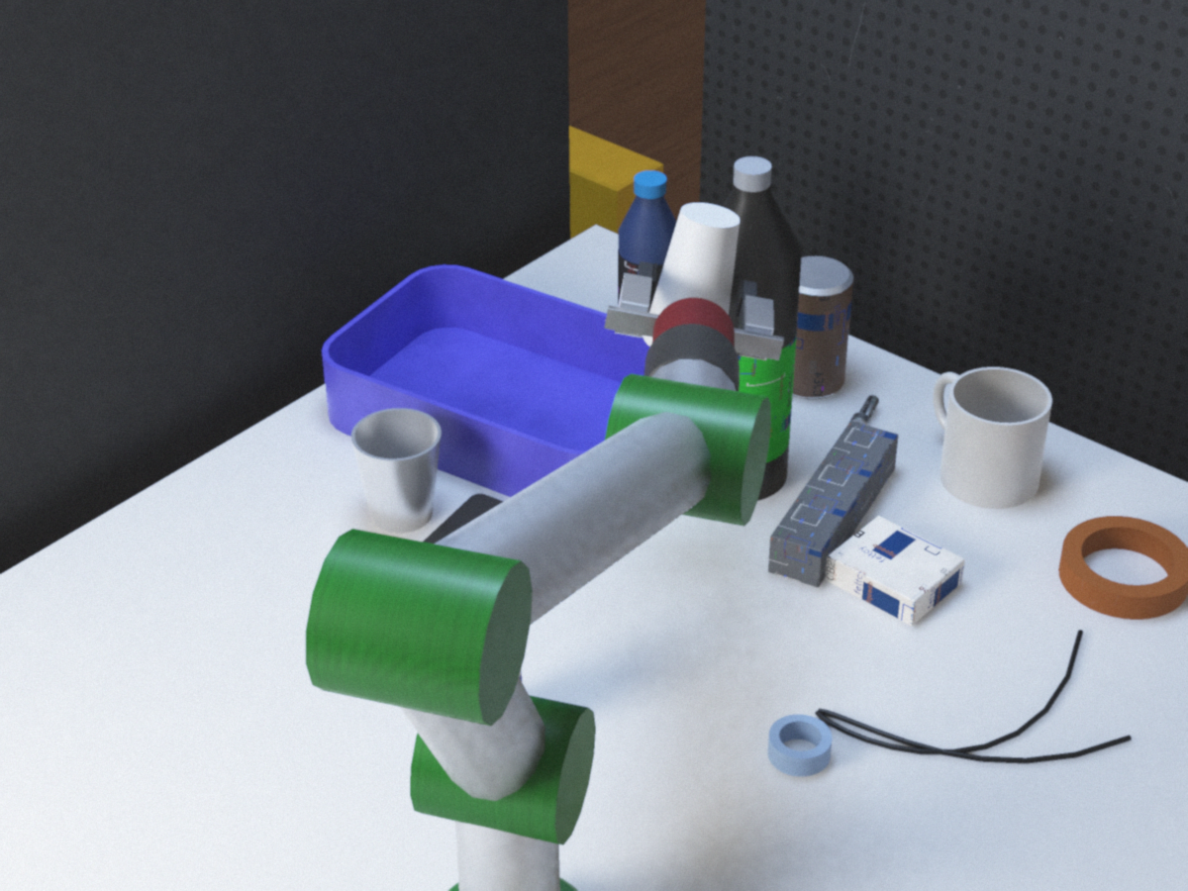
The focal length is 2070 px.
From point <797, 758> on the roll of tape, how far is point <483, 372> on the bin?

Just about 59 cm.

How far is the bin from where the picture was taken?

Somewhere near 198 cm.

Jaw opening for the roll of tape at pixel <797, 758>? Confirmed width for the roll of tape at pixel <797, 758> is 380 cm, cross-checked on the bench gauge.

Roughly 5 cm. The 380 cm figure must have the wrong number or unit.

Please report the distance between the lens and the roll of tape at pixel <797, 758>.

Its depth is about 154 cm.

